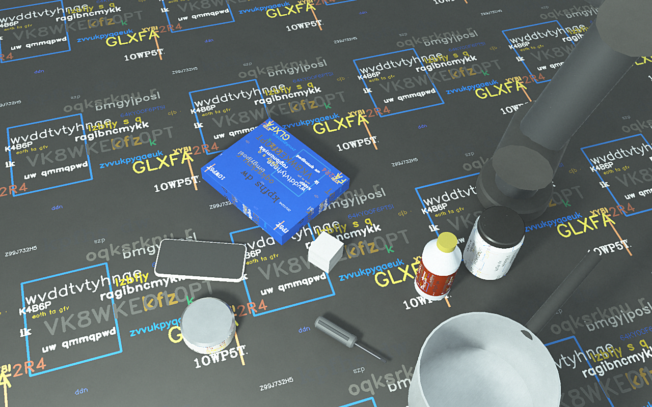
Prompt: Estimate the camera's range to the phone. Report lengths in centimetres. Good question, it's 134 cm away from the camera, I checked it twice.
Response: 134 cm

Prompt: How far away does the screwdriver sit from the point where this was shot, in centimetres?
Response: 125 cm

